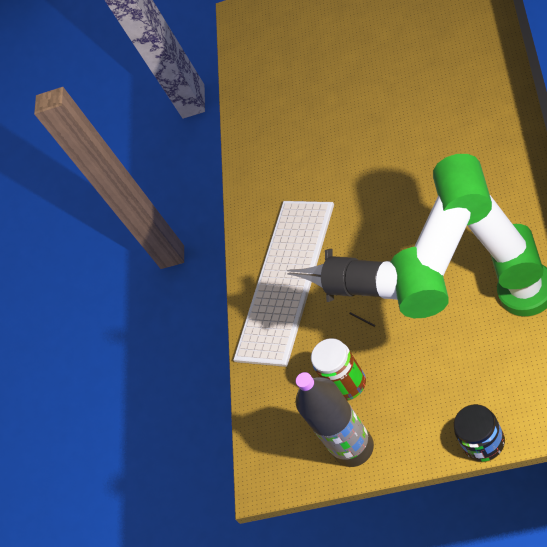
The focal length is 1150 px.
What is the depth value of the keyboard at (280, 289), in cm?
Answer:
About 264 cm
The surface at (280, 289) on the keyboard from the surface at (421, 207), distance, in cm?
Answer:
About 37 cm
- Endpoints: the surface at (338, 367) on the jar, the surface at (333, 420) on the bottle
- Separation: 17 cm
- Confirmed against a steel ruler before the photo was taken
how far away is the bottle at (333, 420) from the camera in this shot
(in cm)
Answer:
About 218 cm
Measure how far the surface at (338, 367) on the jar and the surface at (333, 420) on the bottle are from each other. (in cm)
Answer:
17 cm
